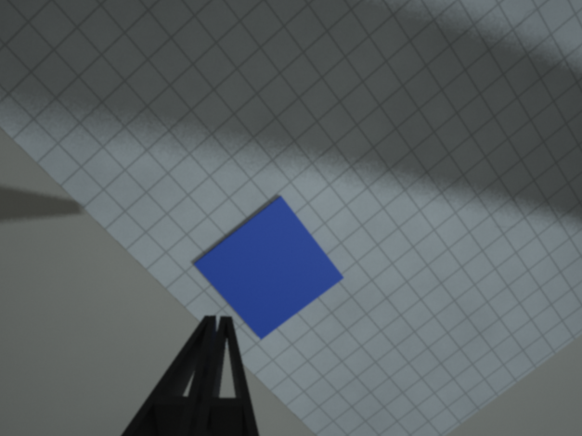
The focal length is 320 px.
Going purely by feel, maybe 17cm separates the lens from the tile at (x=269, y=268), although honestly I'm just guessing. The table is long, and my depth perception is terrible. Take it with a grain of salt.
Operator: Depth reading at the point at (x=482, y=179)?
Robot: 16.4cm
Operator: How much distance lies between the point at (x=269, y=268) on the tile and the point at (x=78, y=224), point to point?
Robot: 8.9cm
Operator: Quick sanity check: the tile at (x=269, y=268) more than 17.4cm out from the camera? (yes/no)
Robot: No
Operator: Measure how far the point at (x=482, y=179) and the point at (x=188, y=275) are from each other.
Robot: 14.6cm
